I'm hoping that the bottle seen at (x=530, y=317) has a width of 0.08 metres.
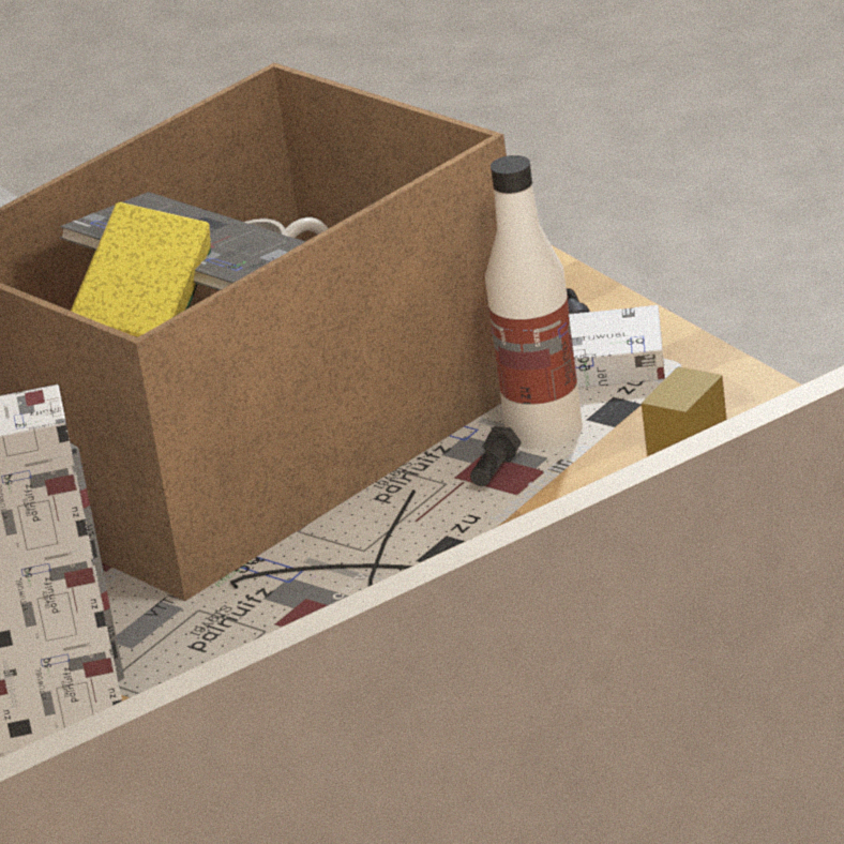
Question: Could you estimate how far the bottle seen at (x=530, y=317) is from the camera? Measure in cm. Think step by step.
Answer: True span: about 5.9 cm
Opposite edges: (488, 306), (566, 297)
Apparent span = sqrt((566 - 488)^2 + (306 - 297)^2) = 79 px
Focal length: about 3740 px
Distance from the camera = focal length * true span / apparent span = 3740 * 5.9 / 79 = 279.3 cm
